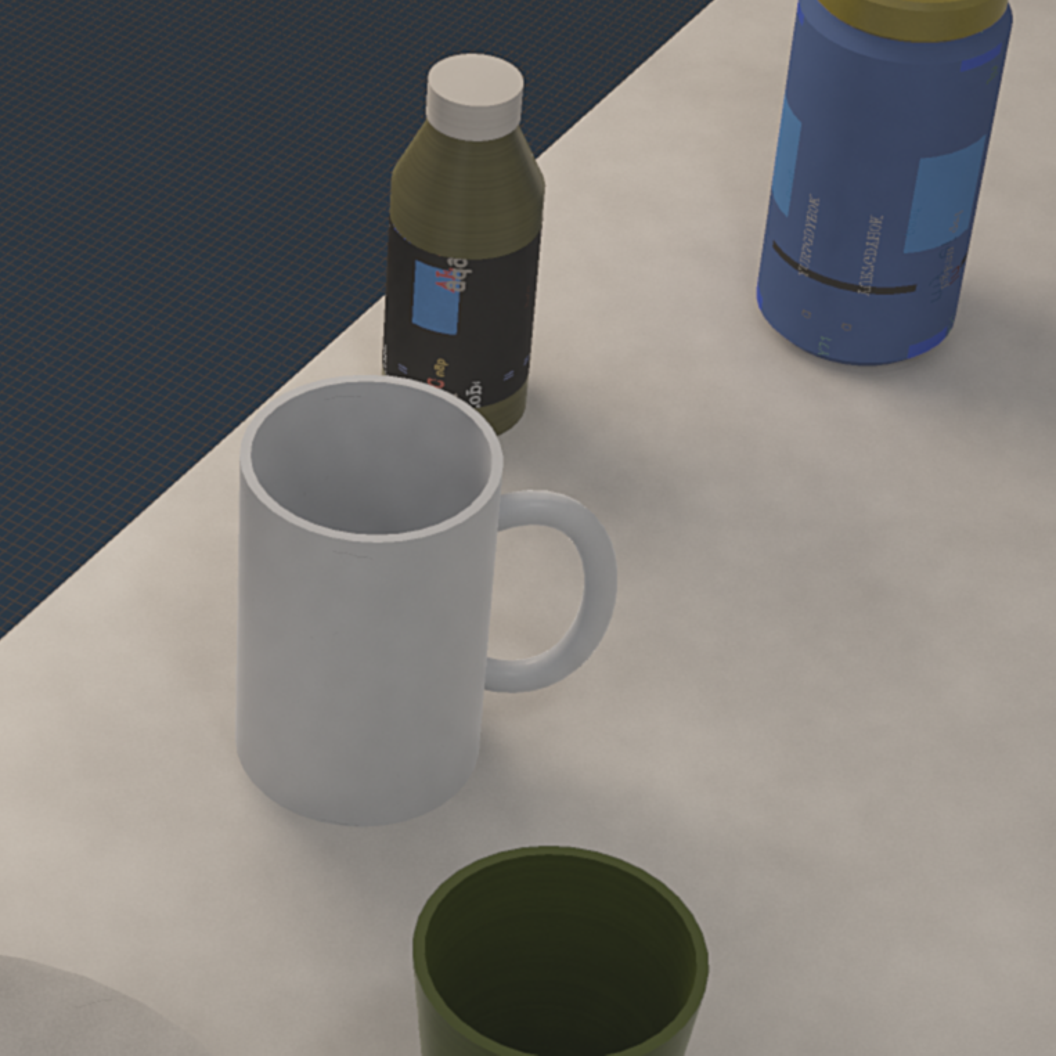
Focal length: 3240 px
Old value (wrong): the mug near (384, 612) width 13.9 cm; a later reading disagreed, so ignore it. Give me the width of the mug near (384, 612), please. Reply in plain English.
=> Just about 11 cm.
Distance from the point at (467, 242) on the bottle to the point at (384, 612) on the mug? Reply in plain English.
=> My estimate is 18.1 cm.
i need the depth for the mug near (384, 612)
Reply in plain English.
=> Roughly 89.6 cm from the viewpoint.
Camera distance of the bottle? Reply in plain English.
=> About 103.4 cm.
